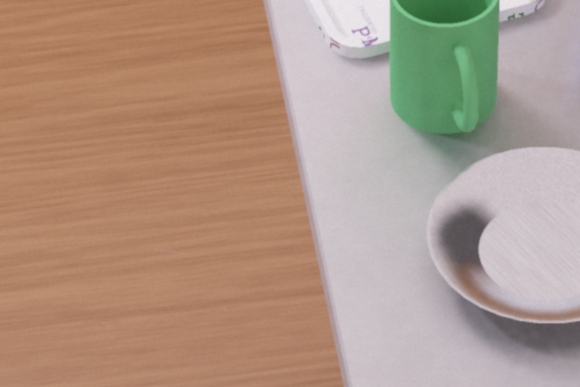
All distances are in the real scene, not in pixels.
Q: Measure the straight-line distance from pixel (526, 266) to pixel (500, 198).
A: The vector from pixel (526, 266) to pixel (500, 198) has a length of 0.06 metres.
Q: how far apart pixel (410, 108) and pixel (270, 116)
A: A string stretched from pixel (410, 108) to pixel (270, 116) would measure 1.07 metres.
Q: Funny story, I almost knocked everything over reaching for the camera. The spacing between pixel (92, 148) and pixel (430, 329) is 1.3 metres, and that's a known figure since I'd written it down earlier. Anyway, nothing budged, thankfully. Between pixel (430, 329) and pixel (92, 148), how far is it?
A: As the crow flies, pixel (92, 148) to pixel (430, 329) is 1.3 metres.
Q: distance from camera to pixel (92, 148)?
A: The range from the camera to pixel (92, 148) is 3.35 metres.
